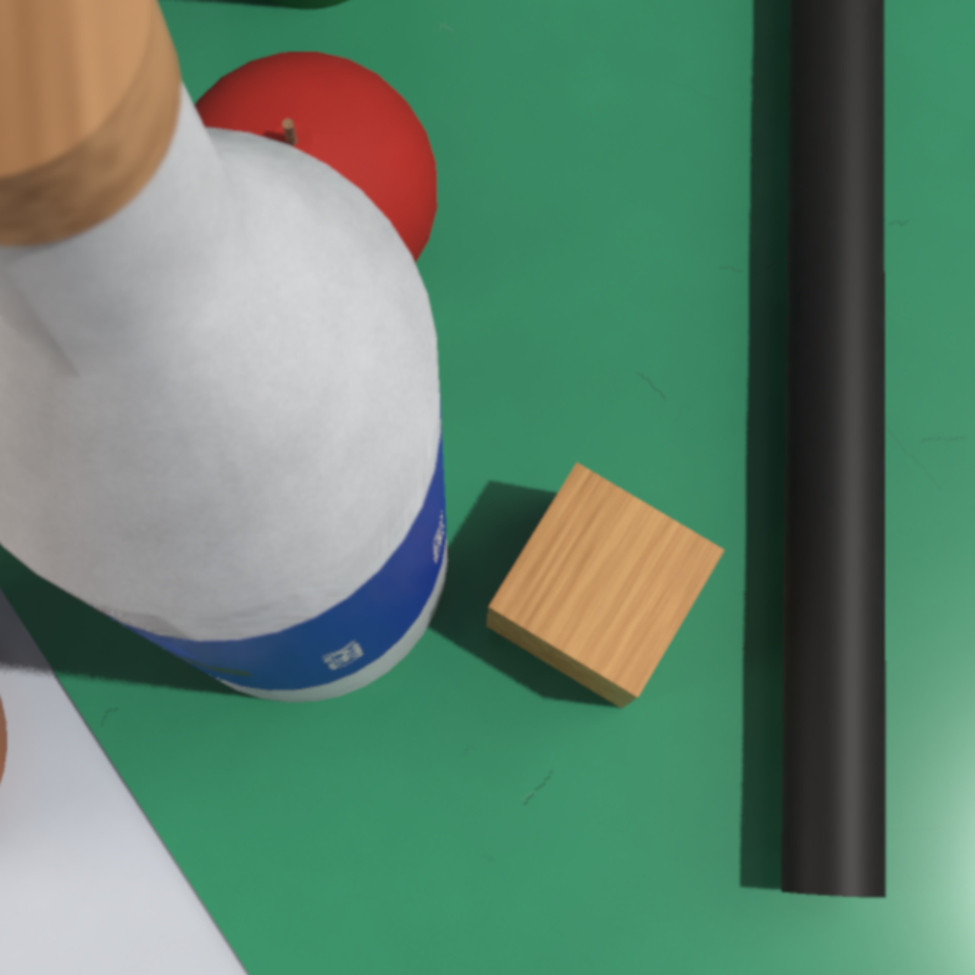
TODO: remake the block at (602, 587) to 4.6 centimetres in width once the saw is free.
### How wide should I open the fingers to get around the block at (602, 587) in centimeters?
3.9 centimetres

